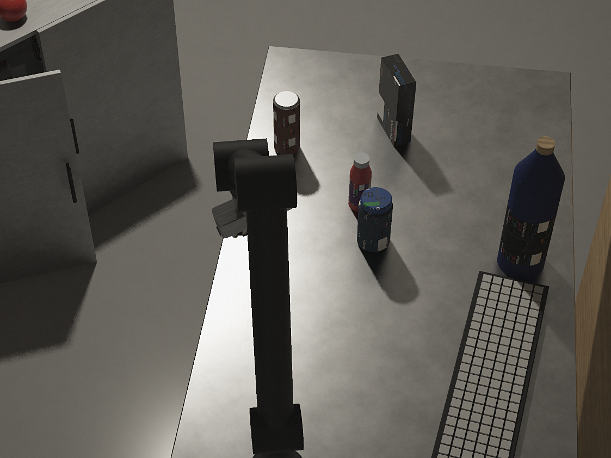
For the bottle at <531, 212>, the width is 0.09 m.
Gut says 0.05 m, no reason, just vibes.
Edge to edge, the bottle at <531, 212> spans 0.09 m.
